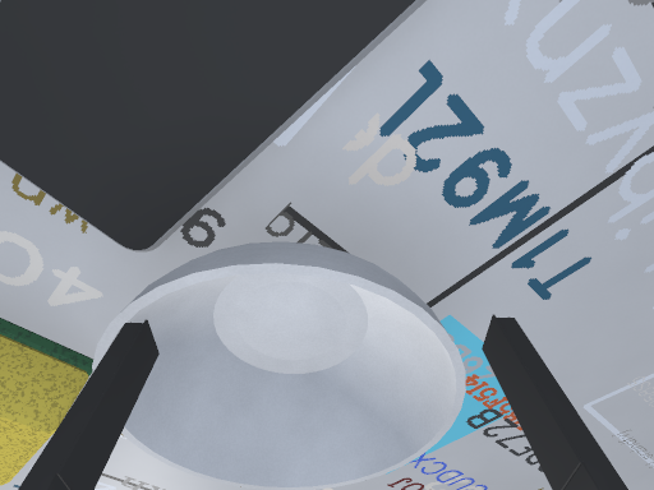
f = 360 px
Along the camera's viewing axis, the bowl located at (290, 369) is 16.8 centimetres out.
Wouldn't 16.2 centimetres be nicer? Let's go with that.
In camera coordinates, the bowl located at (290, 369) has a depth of 16.8 centimetres.
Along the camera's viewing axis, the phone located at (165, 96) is 9.9 centimetres out.
